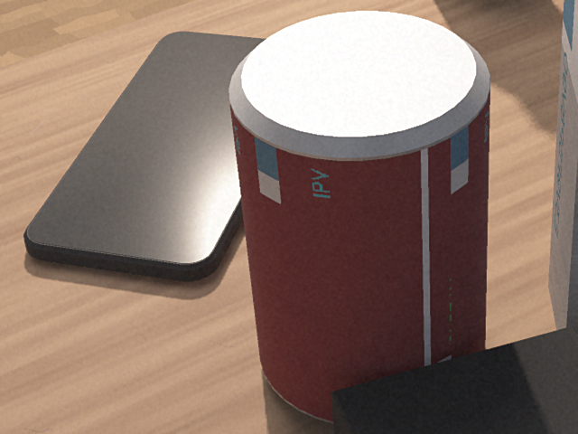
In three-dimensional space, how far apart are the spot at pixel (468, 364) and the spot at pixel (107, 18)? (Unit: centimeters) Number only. 199.1
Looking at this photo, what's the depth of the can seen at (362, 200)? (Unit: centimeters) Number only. 37.2
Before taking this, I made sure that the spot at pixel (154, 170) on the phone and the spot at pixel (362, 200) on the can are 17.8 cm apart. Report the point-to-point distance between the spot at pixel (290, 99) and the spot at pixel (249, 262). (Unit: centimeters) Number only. 6.3
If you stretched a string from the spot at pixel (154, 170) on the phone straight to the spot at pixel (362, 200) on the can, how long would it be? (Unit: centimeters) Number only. 17.8
